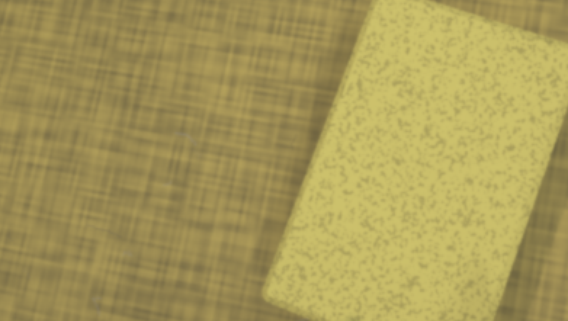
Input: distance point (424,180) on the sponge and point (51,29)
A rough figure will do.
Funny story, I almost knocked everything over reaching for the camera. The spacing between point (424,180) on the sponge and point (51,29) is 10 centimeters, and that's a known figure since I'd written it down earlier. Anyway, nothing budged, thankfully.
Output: 10 centimeters
